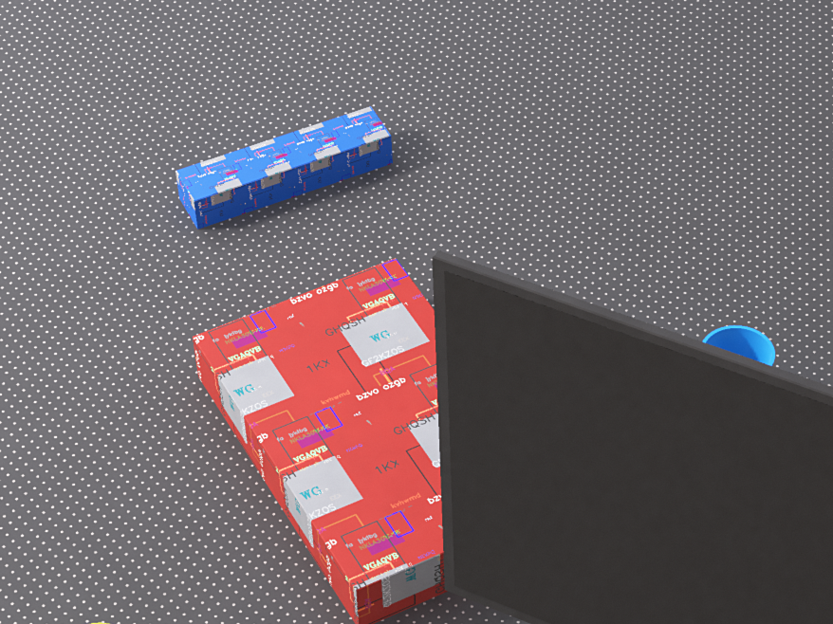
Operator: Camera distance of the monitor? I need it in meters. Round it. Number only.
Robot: 1.7
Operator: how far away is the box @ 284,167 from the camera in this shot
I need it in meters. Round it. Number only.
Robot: 2.4
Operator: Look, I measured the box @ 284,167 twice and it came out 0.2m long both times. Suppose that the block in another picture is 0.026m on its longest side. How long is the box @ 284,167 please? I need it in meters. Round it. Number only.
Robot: 0.2
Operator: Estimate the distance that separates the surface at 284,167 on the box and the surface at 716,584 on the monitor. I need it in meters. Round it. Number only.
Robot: 0.8
